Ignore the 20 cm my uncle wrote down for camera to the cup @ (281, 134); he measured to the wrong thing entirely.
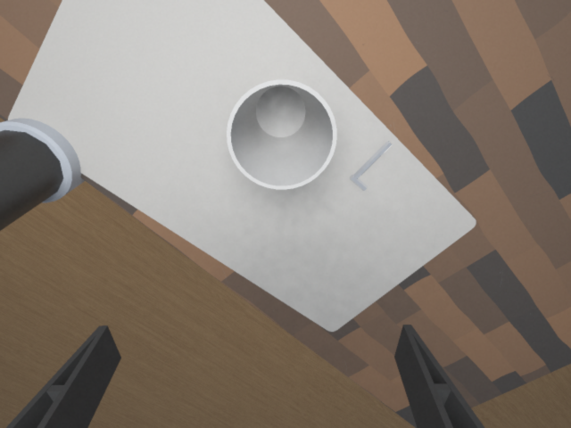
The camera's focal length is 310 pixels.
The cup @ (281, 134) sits 33 cm from the camera.
